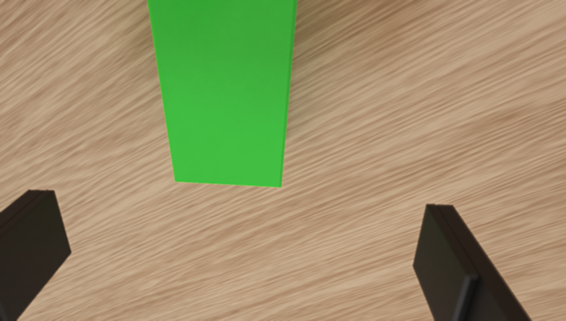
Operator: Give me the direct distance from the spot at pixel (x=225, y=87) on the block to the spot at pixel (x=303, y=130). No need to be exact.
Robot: 0.06 m
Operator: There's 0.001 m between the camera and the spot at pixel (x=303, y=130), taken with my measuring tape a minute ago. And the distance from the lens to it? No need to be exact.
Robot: That 0.001 m doesn't fit this picture. I'd estimate 0.18 m.
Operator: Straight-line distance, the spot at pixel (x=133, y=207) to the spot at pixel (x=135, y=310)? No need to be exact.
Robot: 0.11 m
